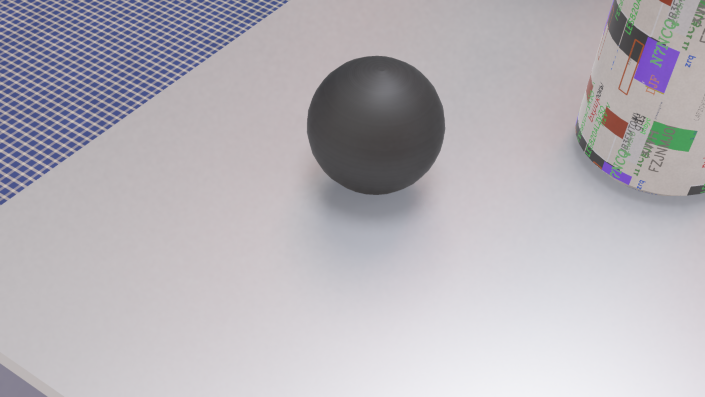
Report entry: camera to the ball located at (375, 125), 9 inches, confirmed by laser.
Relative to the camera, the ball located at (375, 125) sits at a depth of 9 inches.
